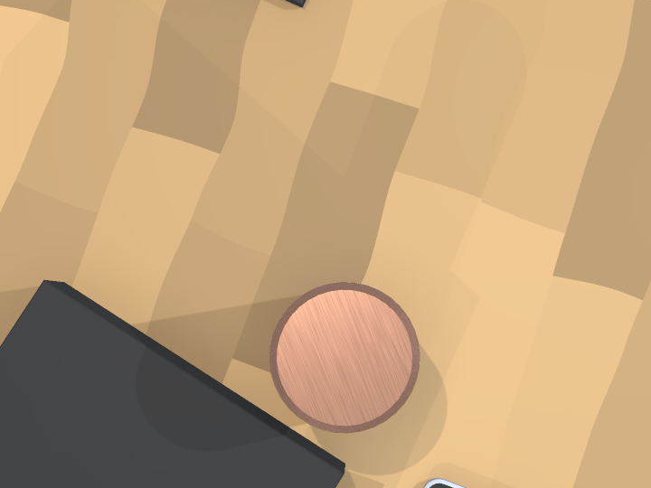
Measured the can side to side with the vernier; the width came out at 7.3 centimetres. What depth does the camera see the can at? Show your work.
Physical span ~ 7.3 cm (from the question)
Endpoints: (269, 357), (419, 357)
Span in pixels = 419 - 269 = 150 px
Focal length ~ 990 px
Depth = focal length * physical span / span in pixels = 990 * 7.3 / 150 = 48.2 cm
